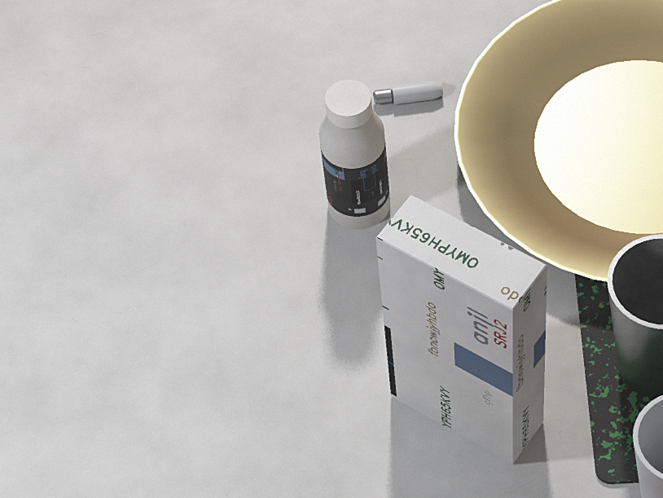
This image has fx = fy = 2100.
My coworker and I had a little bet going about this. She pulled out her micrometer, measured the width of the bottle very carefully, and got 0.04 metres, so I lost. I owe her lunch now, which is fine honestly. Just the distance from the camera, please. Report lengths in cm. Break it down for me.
Real size ~ 4.0 cm (from the question)
Opposite edges: (322, 157), (385, 151)
Size in pixels = sqrt((385 - 322)**2 + (157 - 151)**2) = 63 px
Depth = focal length * real size / size in pixels = 2100 * 4.0 / 63 = 133.3 cm
